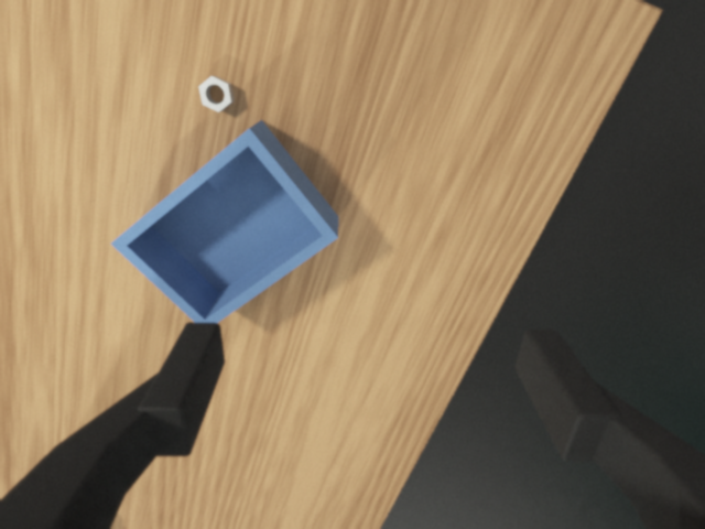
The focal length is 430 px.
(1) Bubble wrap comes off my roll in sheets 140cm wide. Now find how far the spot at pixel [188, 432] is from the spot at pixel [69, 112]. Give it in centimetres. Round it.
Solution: about 30cm
